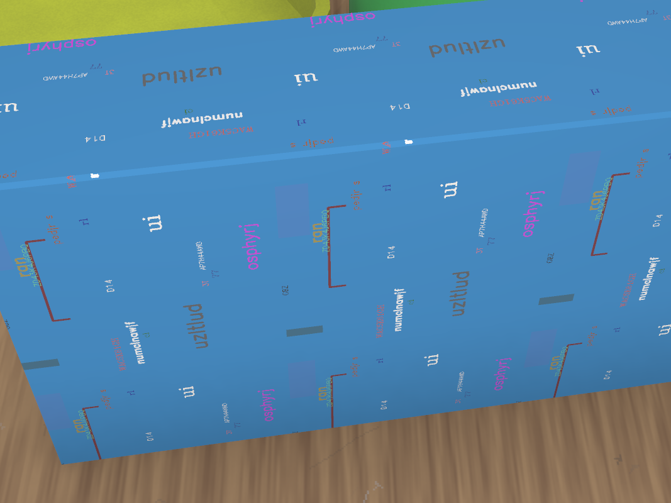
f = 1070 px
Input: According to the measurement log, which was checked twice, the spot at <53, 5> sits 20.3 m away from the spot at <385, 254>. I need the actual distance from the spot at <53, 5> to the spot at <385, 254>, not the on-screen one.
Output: That 20.3 m doesn't fit this picture. I'd estimate 20.3 centimetres.
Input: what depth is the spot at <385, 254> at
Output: around 20.9 centimetres
